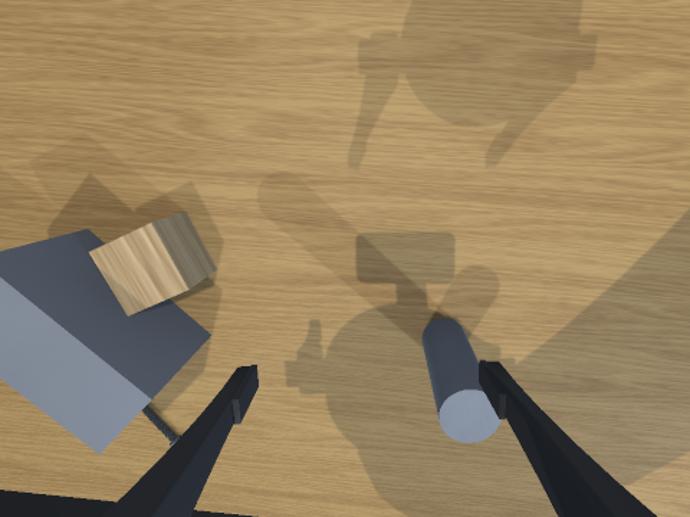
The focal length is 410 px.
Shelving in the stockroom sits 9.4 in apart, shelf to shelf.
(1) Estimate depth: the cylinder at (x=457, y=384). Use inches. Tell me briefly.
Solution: The cylinder at (x=457, y=384) sits 8 in from the camera.
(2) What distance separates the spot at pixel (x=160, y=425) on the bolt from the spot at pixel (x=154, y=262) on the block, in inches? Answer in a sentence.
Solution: In the real scene, the spot at pixel (x=160, y=425) on the bolt and the spot at pixel (x=154, y=262) on the block are separated by 5.9 in, point to point.
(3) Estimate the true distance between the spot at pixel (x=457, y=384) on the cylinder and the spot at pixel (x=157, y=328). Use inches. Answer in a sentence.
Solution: A string stretched from the spot at pixel (x=457, y=384) on the cylinder to the spot at pixel (x=157, y=328) would measure 7.5 in.
